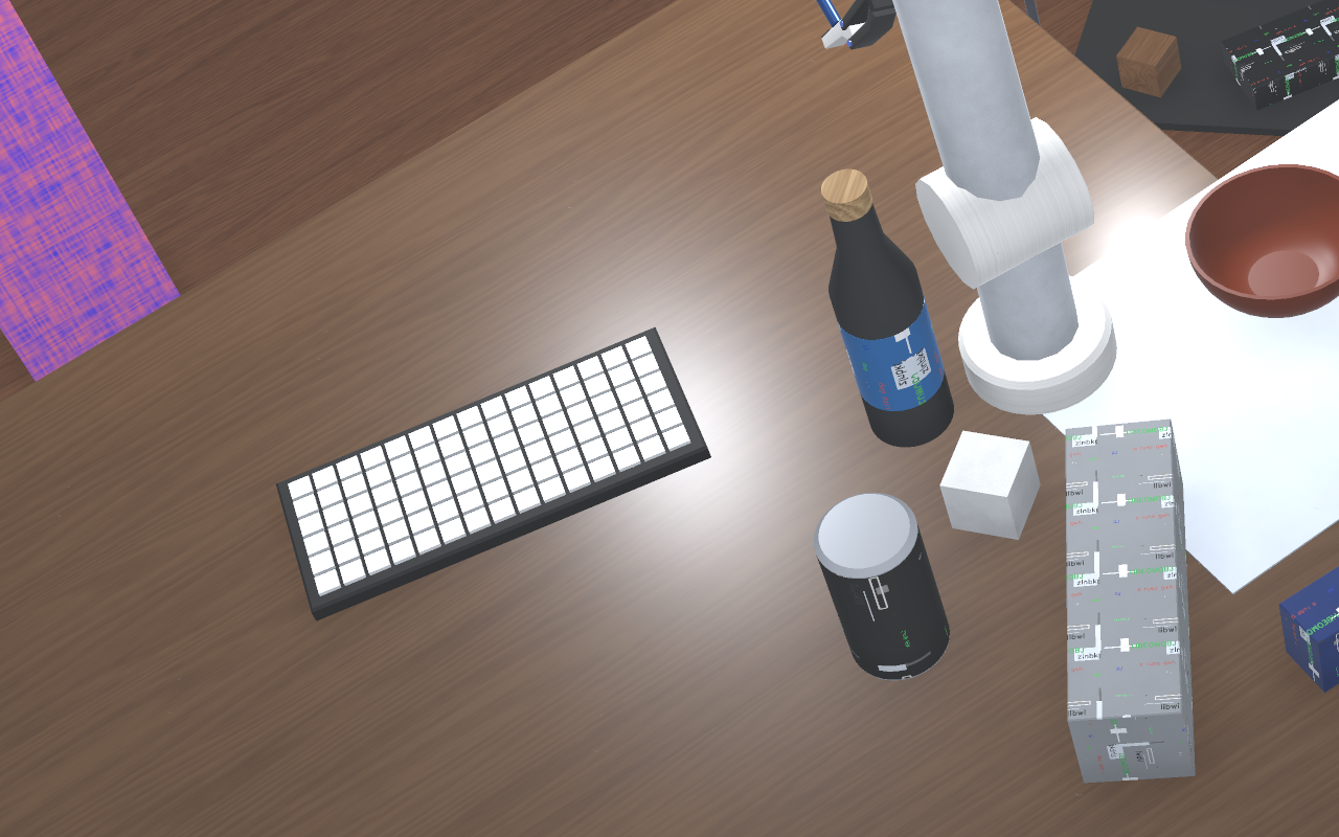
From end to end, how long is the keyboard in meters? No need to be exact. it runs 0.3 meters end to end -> 0.3 meters
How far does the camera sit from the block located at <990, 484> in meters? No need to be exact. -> 1.8 meters
